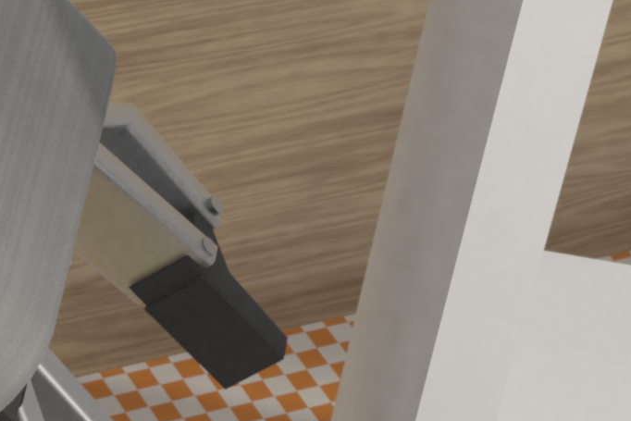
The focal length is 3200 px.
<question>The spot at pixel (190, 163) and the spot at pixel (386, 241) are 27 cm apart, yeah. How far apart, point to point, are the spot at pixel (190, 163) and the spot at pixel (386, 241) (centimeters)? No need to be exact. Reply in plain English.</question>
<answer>27 cm</answer>
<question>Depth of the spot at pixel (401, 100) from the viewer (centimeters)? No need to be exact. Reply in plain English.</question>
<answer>90 cm from the camera.</answer>
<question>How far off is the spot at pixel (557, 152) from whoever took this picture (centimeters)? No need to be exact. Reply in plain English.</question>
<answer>The camera is 47 cm from the spot at pixel (557, 152).</answer>
